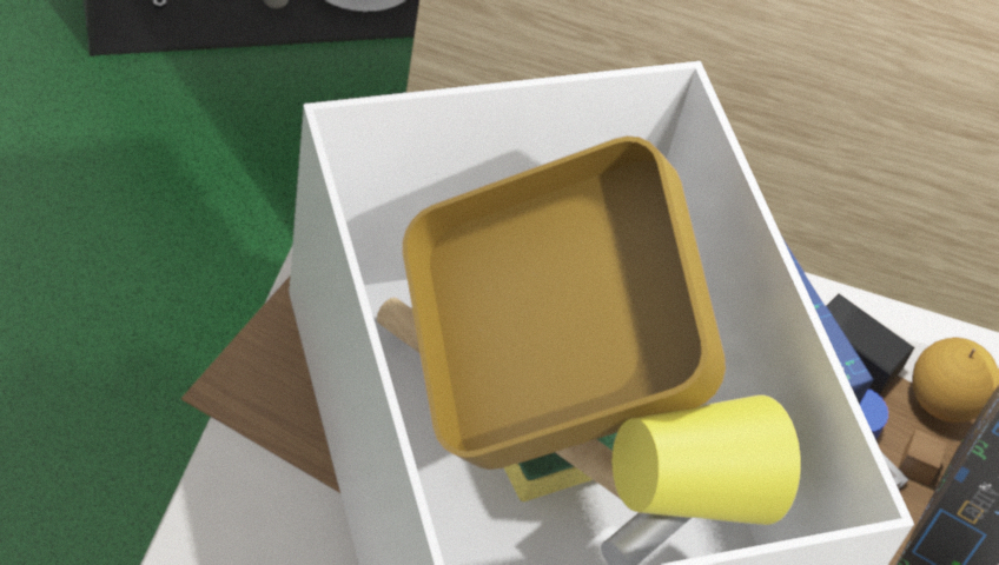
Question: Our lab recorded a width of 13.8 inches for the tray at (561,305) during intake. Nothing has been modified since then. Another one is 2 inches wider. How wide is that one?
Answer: 15.8 inches

